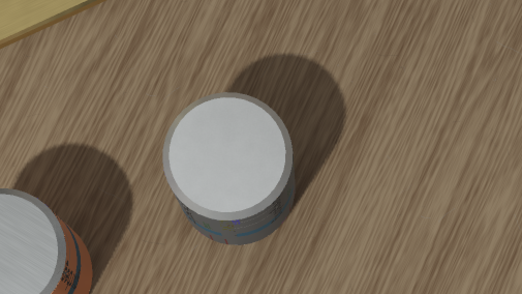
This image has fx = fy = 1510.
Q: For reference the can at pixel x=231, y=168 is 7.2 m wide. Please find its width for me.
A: Roughly 7.2 centimeters. The 7.2 m figure must have the wrong number or unit.
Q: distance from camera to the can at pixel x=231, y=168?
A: approximately 85.1 centimeters
